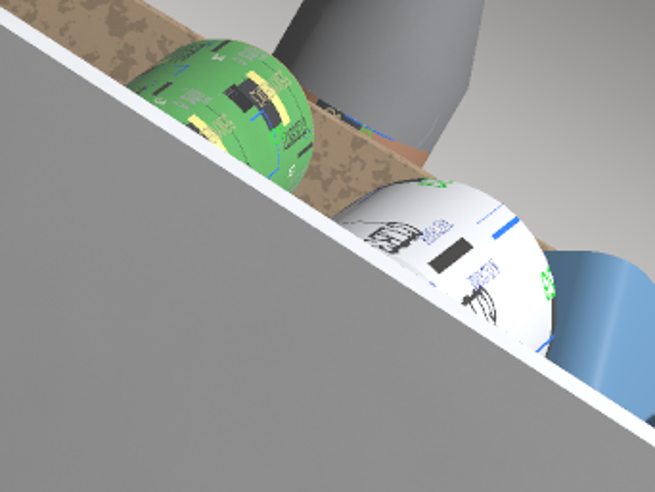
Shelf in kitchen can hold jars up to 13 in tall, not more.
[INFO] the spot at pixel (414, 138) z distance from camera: 66.1 in
